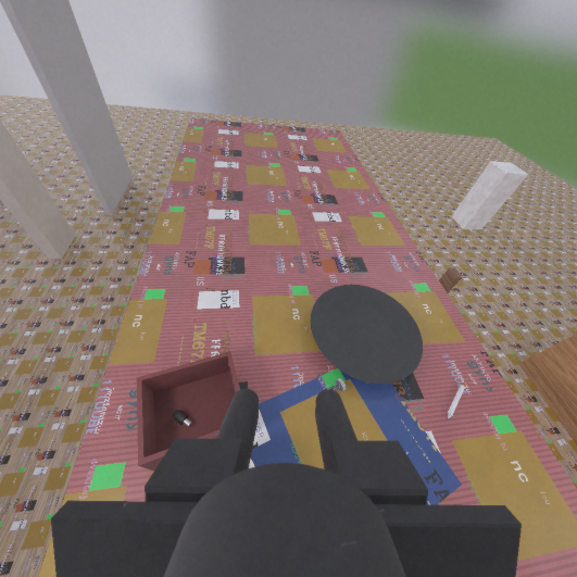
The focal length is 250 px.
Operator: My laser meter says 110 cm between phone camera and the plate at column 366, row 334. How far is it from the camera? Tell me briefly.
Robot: 110 cm, going by the figure you gave.
